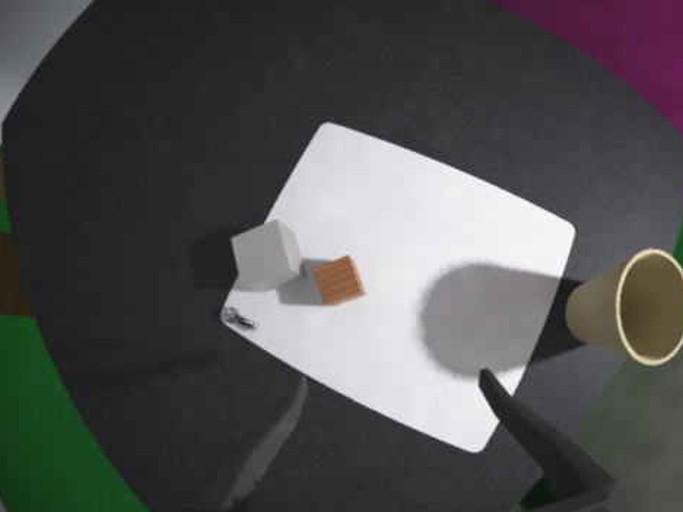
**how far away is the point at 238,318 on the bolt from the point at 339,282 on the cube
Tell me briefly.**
Roughly 10.7 centimetres in a straight line.

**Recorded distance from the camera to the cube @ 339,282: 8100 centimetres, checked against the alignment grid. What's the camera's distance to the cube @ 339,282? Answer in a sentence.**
About 25.5 centimetres, going by the photo. Is 8100 centimetres a typo?

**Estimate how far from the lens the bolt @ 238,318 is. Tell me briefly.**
About 28.9 centimetres from the camera.

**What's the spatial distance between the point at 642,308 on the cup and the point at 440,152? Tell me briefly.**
Estimated: 23.7 centimetres.

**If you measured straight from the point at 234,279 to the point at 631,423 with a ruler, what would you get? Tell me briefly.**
Around 65.5 centimetres.

